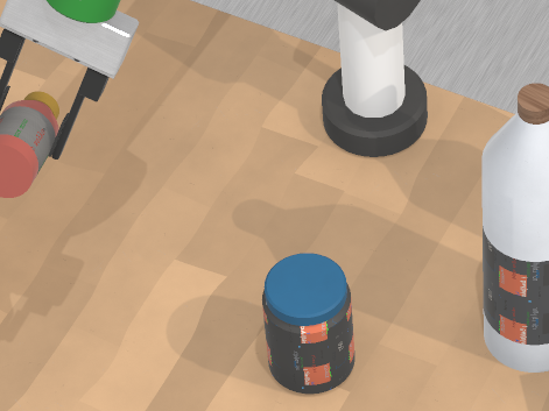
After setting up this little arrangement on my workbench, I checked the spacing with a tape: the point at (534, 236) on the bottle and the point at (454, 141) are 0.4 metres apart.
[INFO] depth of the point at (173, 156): 3.52 metres.
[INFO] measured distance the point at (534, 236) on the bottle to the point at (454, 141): 0.4 metres.
